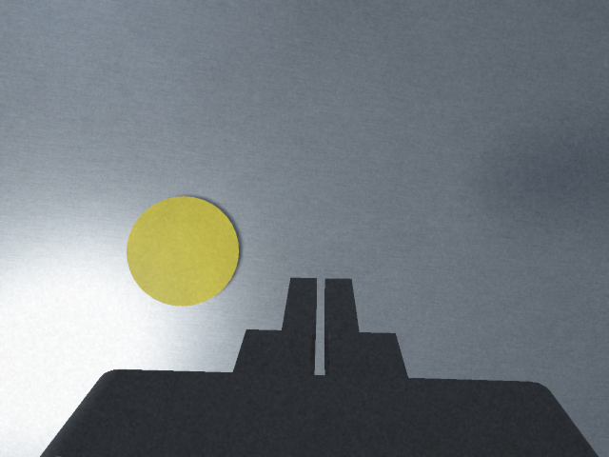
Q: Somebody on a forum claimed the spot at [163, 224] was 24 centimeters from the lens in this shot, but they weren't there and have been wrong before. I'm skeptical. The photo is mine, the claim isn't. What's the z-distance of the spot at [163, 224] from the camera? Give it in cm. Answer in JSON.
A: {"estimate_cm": 32.7}
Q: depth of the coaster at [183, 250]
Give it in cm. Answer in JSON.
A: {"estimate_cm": 32.8}
